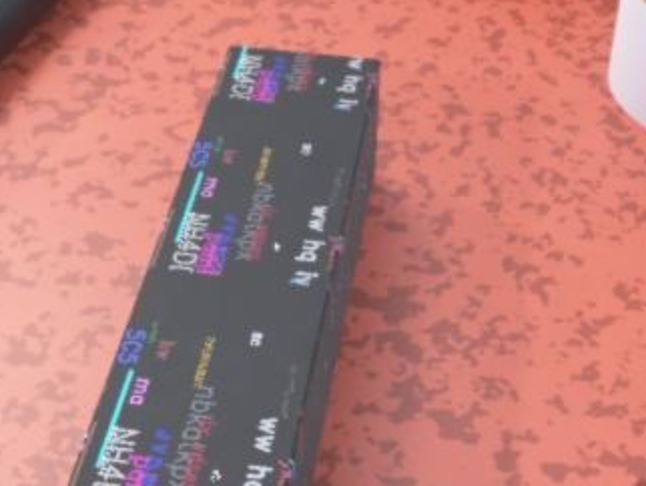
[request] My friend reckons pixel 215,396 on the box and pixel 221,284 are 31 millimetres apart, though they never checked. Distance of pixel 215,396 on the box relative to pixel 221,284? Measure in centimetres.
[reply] 3.6 centimetres
